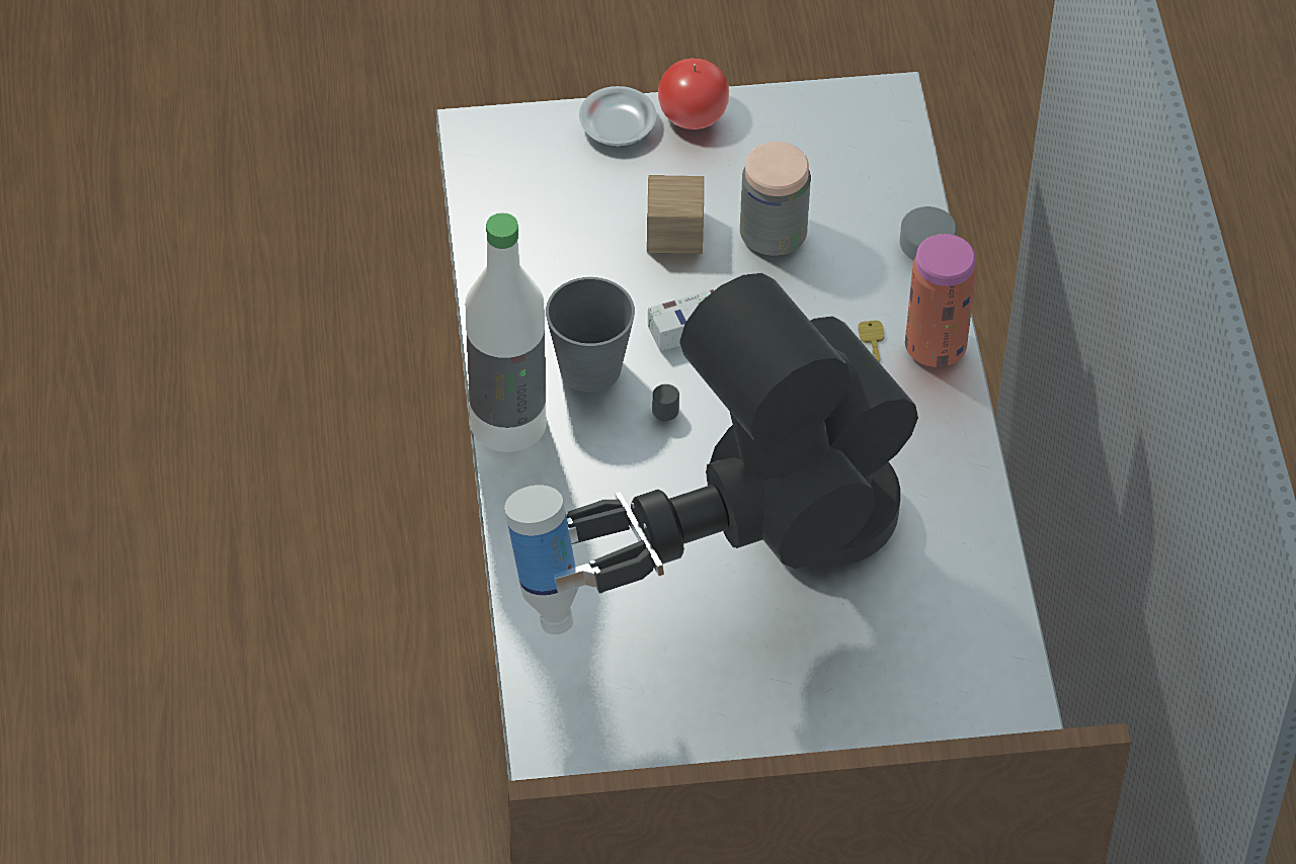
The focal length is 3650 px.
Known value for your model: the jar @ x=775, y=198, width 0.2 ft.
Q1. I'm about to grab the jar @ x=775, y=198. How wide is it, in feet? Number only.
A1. 0.2

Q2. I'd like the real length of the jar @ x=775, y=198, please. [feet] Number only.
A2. 0.3

